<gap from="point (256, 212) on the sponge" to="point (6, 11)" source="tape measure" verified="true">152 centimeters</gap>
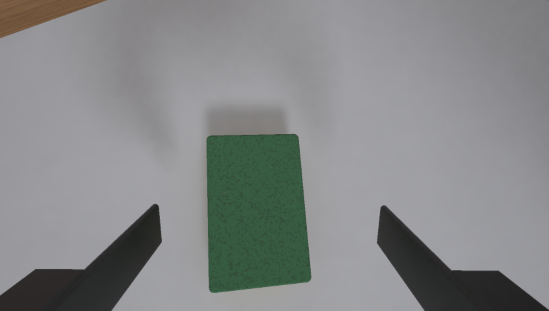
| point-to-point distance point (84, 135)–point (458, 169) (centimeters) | 26.6 |
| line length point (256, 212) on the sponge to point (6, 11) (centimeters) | 152 |
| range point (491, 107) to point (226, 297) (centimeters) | 25.5 |
